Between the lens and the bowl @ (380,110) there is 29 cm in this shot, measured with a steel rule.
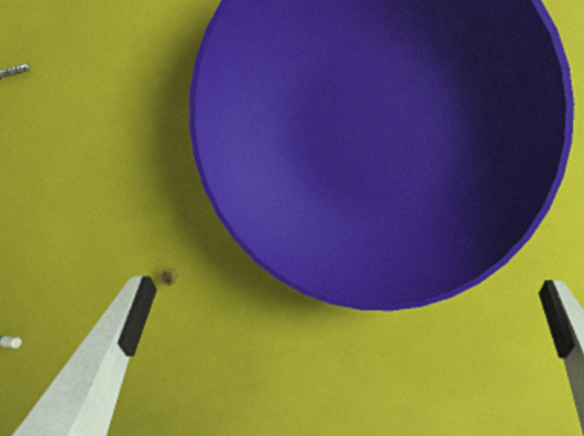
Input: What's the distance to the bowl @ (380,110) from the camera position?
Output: 29 cm
